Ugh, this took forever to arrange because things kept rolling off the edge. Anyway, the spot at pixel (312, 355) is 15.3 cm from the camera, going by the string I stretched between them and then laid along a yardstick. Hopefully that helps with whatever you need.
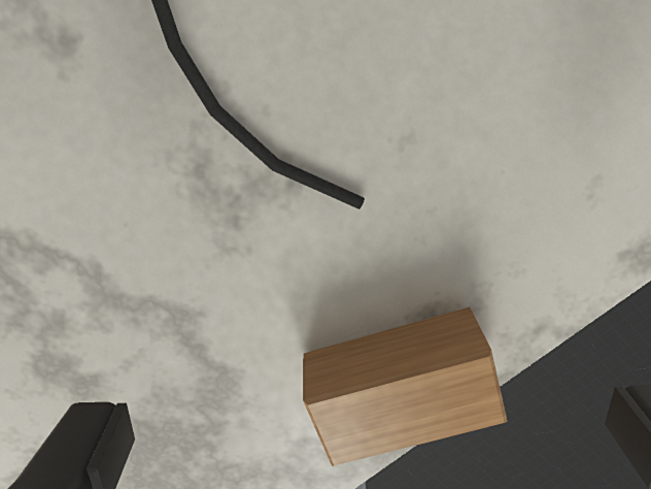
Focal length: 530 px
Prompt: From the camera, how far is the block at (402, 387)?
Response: The camera is 13.5 cm from the block at (402, 387).

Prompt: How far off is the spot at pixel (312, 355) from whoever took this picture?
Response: You said it's 15.3 cm.

